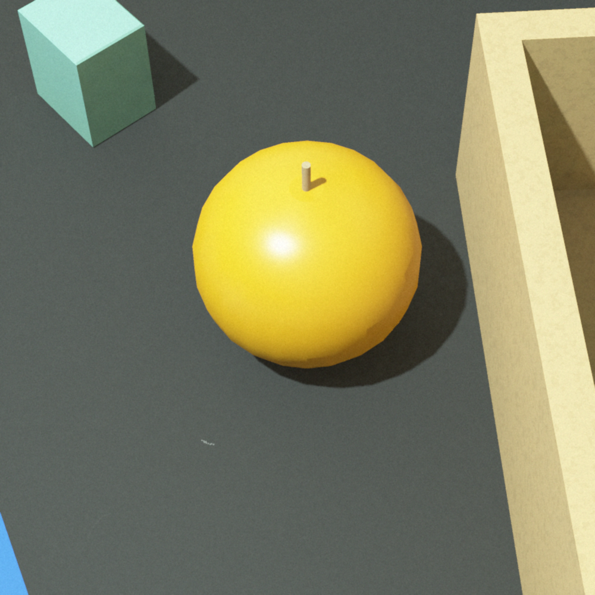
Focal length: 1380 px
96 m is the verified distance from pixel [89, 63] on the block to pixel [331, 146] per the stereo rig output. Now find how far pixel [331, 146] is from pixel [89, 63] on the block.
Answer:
I think there's been a mix-up: it looks like 96 mm, not 96 m.
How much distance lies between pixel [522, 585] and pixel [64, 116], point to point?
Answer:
229 mm
